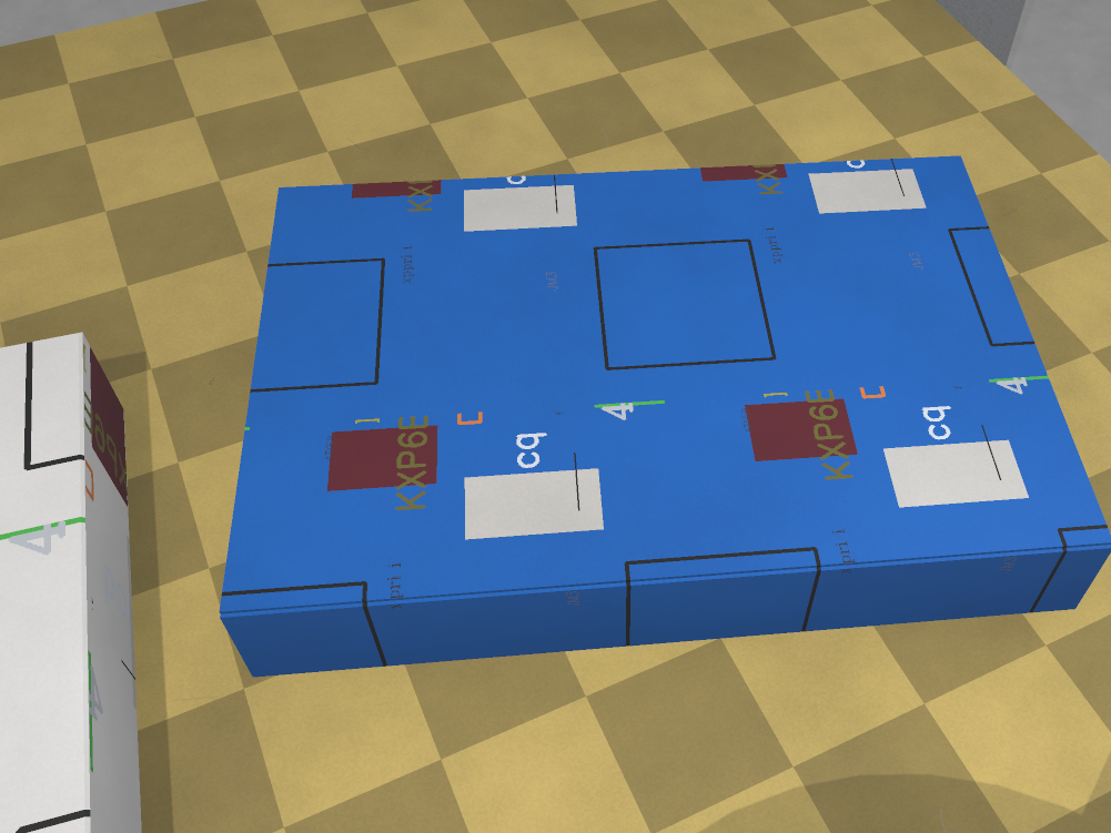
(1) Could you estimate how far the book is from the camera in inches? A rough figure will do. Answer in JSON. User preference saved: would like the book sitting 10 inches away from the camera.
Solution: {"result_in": 13}
